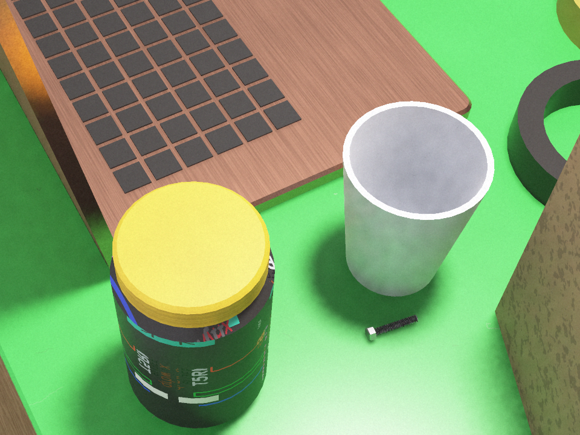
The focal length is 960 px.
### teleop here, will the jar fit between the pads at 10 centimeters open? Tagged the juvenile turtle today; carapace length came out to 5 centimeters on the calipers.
Yes

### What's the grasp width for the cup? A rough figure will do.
I'd estimate 6 centimeters.

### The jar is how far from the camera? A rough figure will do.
Looks like 36 centimeters.

